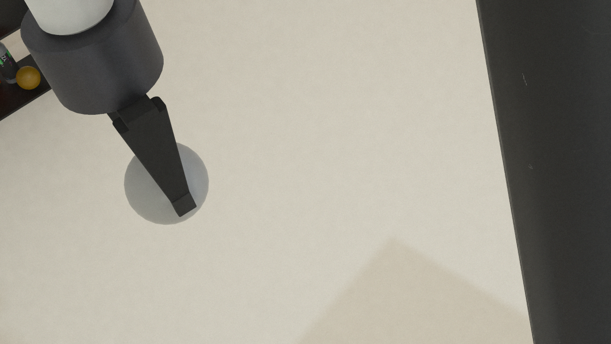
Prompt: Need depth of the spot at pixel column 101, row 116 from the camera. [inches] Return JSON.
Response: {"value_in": 83.6}

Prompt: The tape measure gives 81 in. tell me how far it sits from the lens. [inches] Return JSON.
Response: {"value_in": 81}

